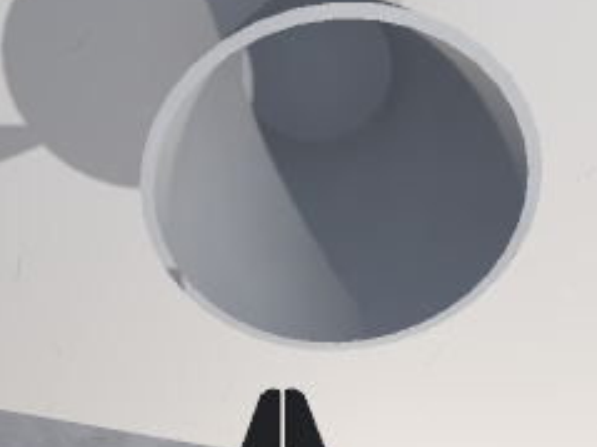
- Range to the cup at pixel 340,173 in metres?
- 0.207 metres.
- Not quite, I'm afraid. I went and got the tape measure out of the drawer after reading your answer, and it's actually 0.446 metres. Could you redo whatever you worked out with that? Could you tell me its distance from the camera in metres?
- 0.446 metres.
